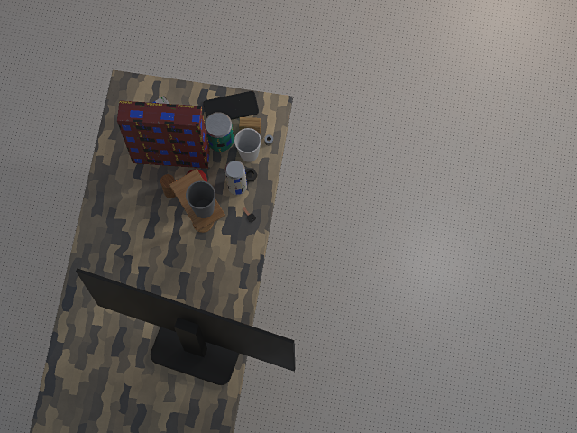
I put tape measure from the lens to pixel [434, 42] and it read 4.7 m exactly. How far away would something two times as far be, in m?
9.4 m
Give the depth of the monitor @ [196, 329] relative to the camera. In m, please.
3.32 m
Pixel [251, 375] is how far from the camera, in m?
4.3 m
